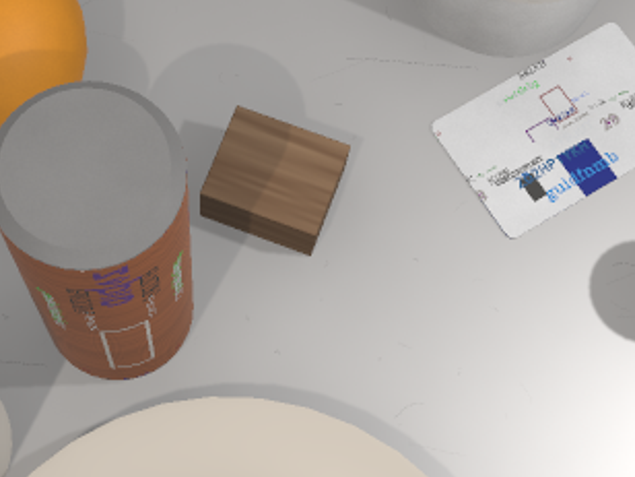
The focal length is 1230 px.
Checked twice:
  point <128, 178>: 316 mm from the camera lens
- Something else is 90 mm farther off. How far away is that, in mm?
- That comes to 406 mm.
